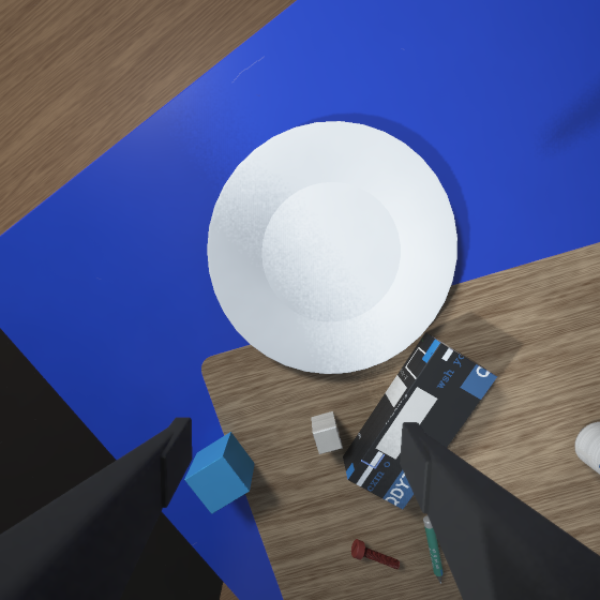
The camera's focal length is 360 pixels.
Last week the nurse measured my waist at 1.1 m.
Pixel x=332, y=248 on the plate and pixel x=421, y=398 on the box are 0.174 m apart.
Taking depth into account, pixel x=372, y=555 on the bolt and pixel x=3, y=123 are 1.543 m apart.
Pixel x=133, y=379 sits 0.391 m from the camera.
